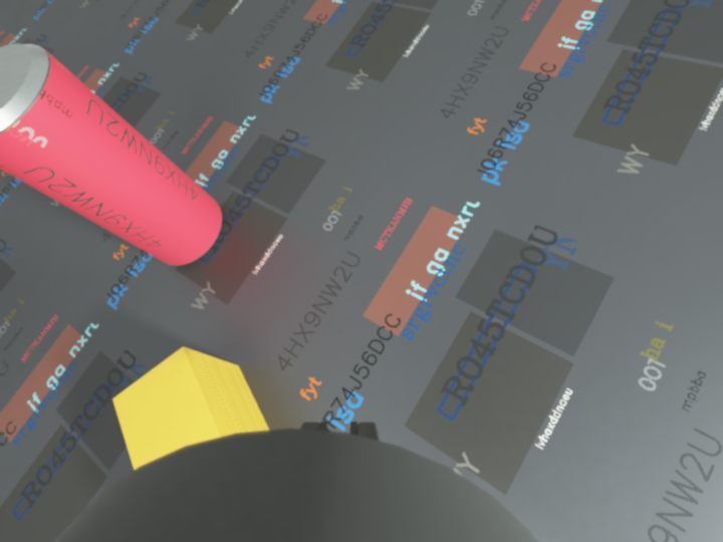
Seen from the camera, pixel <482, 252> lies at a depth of 235 mm.
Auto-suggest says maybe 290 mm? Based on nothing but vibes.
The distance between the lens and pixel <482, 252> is 235 mm.
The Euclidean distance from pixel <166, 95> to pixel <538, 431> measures 365 mm.
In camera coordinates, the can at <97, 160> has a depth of 204 mm.
